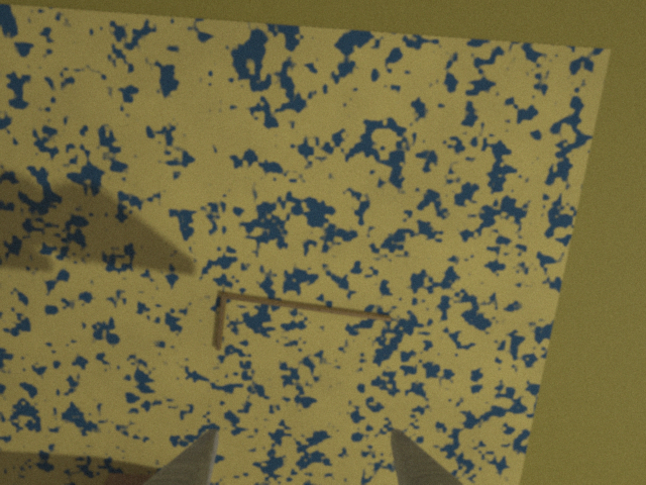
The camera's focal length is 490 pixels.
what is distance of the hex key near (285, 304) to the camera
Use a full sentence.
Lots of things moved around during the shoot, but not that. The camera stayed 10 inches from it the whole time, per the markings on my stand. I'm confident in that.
Along the camera's viewing axis, the hex key near (285, 304) is 10 inches out.
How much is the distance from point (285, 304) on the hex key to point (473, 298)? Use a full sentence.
The direct distance between point (285, 304) on the hex key and point (473, 298) works out to 3.9 inches.
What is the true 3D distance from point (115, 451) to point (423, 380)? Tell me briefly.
The Euclidean distance from point (115, 451) to point (423, 380) measures 7.1 inches.
